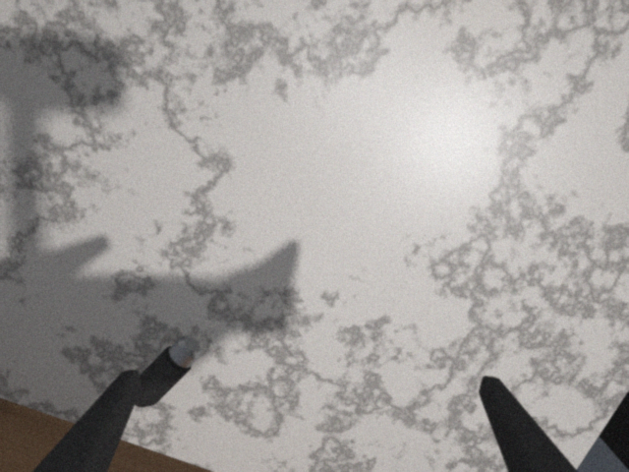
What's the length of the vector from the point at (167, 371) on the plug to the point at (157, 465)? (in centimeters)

Somewhere around 26 centimetres.

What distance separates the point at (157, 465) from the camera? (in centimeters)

The camera is 47 centimetres from the point at (157, 465).

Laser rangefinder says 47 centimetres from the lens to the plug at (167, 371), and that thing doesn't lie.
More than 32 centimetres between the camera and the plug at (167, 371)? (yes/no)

Yes.

